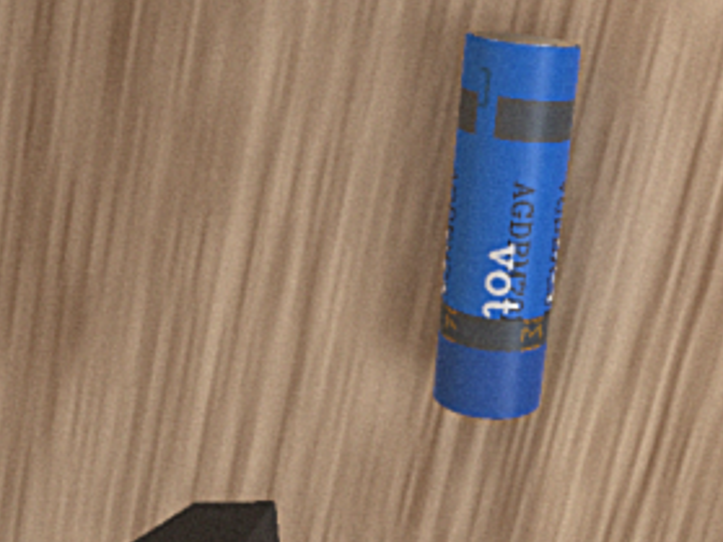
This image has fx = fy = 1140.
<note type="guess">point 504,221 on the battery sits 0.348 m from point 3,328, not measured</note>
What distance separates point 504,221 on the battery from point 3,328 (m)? ~0.107 m
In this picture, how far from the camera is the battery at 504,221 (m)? ~0.202 m
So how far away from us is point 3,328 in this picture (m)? ~0.246 m
